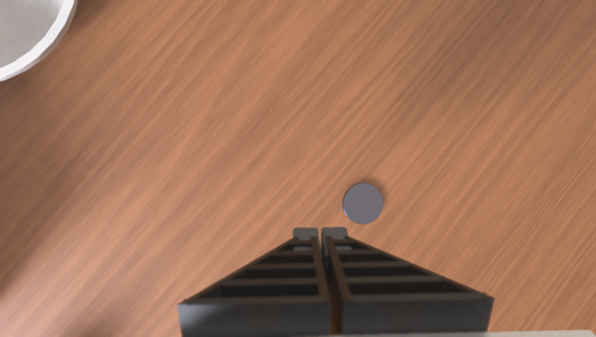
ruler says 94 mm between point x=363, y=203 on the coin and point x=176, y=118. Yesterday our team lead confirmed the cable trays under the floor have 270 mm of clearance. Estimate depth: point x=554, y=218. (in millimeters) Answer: approximately 213 mm
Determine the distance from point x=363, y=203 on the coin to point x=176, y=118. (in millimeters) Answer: 94 mm
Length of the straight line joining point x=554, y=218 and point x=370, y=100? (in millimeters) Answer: approximately 119 mm
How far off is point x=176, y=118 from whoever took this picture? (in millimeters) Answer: approximately 177 mm
